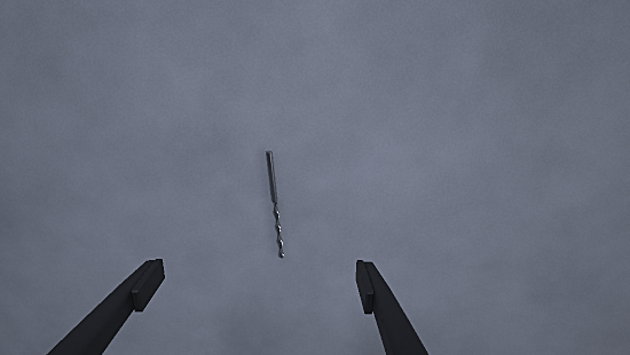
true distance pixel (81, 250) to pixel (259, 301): 4 inches
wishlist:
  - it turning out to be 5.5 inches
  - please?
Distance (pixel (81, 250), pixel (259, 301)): 4 inches
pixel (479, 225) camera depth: 6.5 inches
